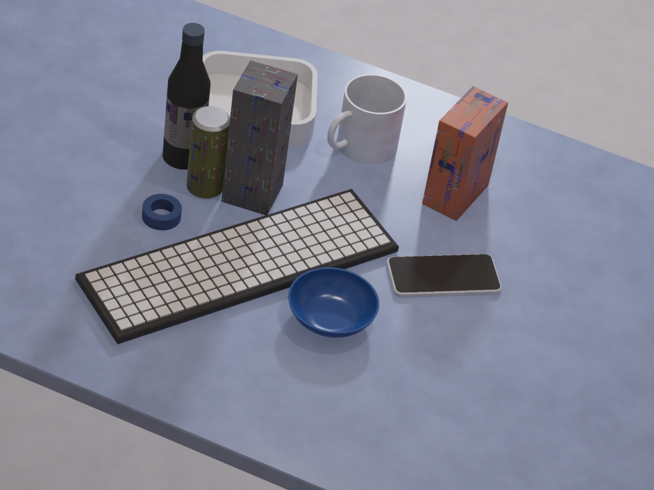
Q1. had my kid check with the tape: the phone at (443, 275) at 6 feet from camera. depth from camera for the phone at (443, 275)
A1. 6 feet

